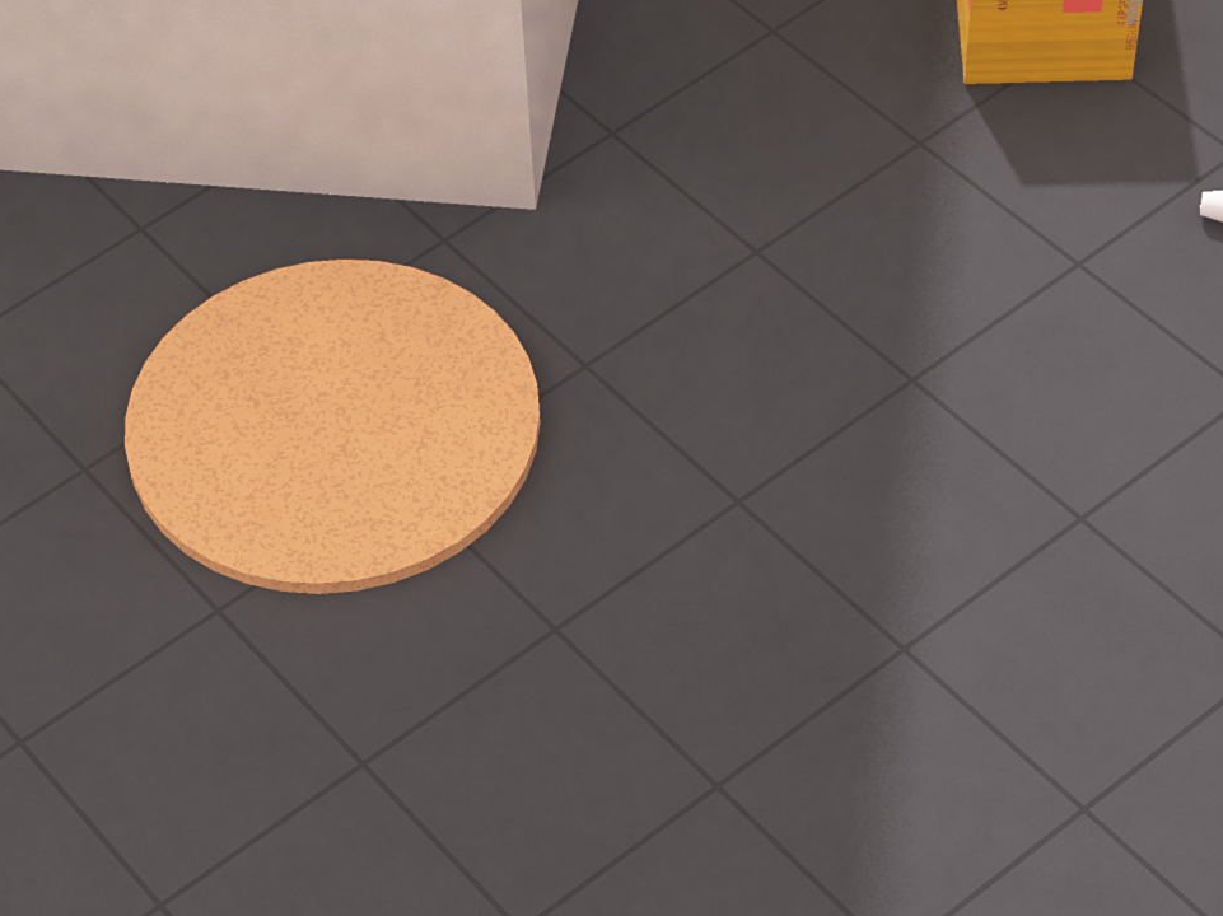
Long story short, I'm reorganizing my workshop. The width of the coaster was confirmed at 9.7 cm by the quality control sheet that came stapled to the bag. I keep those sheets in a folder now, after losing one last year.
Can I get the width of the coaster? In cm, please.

9.7 cm

